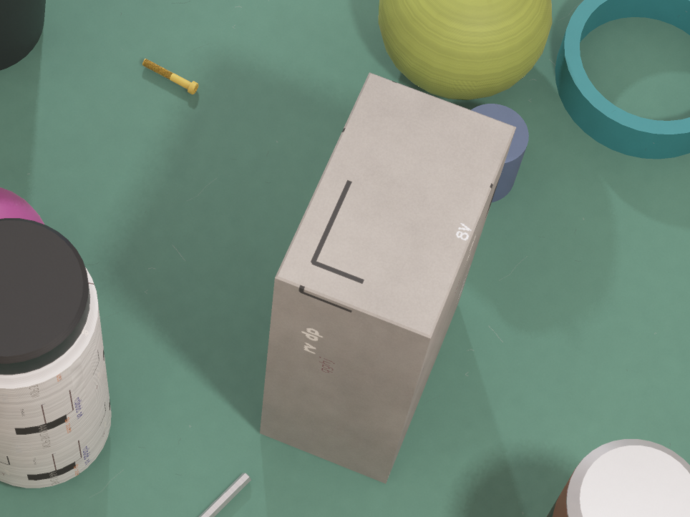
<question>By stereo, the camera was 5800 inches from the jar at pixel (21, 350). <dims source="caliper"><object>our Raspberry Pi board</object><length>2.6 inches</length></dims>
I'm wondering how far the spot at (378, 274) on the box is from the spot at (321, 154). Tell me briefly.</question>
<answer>Just about 8.5 inches.</answer>
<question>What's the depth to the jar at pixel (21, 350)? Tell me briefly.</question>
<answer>I think there's been a mix-up: it looks like 24.7 inches, not 5800 inches.</answer>
